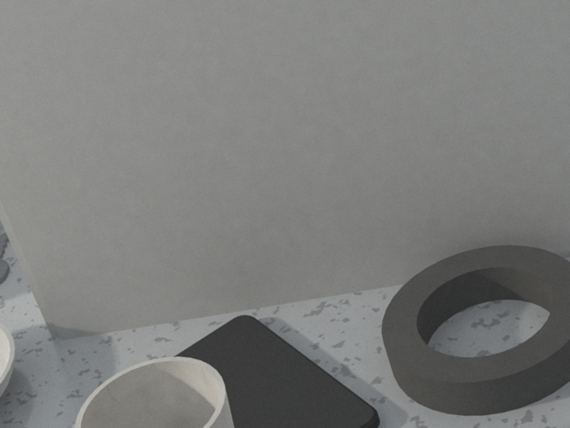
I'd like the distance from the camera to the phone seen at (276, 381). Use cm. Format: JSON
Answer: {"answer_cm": 106.7}
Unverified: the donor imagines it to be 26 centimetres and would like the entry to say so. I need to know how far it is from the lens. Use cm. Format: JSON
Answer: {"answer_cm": 106.7}
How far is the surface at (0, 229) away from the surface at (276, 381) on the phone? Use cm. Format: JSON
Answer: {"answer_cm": 30.4}
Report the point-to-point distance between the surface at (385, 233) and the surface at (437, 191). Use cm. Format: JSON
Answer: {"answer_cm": 4.2}
